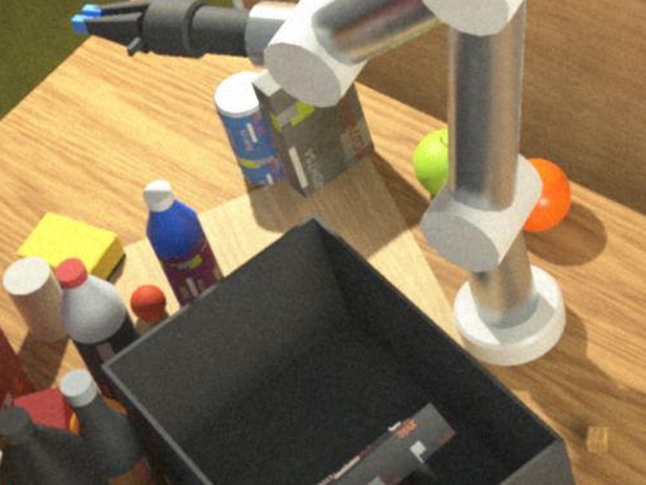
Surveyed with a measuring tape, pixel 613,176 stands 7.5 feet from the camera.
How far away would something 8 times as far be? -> 60 feet
